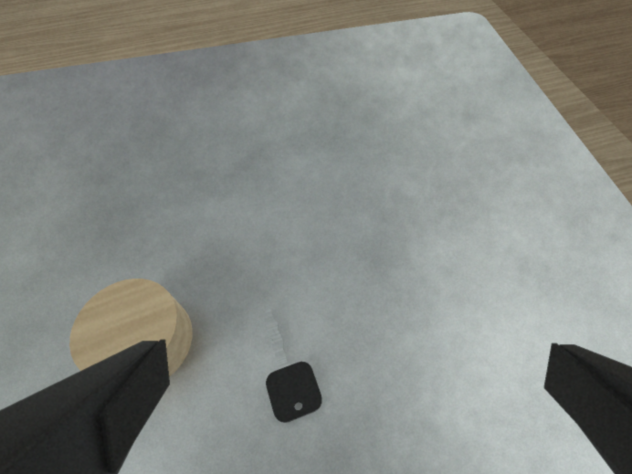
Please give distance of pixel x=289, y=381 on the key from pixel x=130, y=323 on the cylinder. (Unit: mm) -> Approx. 84 mm
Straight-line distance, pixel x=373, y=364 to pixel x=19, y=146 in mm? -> Approx. 304 mm
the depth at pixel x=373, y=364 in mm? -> Approx. 198 mm
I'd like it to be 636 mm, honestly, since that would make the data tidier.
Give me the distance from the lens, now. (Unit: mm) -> Approx. 198 mm
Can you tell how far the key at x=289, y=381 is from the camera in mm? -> Approx. 191 mm
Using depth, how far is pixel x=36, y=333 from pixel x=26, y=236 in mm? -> Approx. 72 mm
